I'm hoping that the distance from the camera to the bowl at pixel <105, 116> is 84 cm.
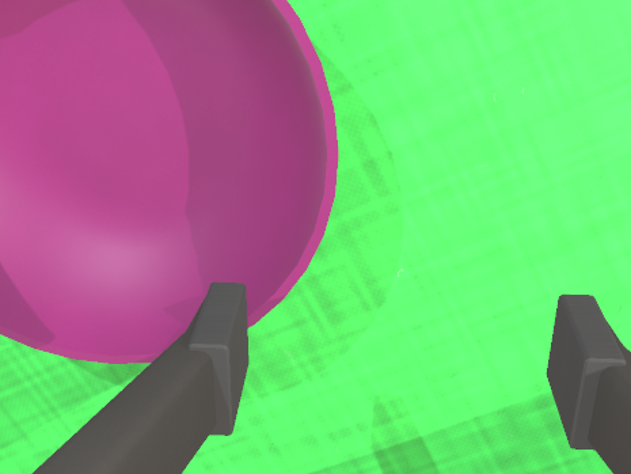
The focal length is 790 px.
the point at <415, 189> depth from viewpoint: 25 cm.
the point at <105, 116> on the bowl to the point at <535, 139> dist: 13 cm.
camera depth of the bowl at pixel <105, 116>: 24 cm.
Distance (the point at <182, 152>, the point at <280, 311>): 6 cm.
